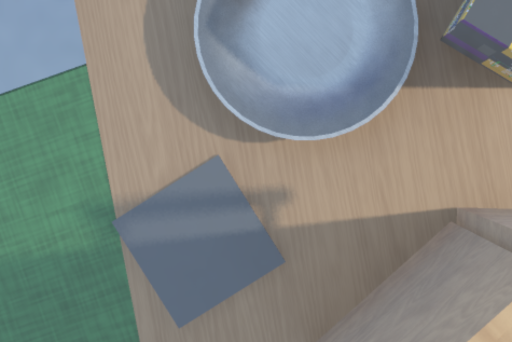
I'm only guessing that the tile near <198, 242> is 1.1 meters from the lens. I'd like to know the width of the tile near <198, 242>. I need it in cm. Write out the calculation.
Distance from the camera ≈ 144.2 cm
Edge pixels: (146, 274), (251, 208)
Size in pixels = √((251 − 146)² + (274 − 208)²) = 124 px
Focal length ≈ 1830 px
Actual size = distance from the camera × size in pixels / focal length = 144.2 × 124 / 1830 = 9.8 cm
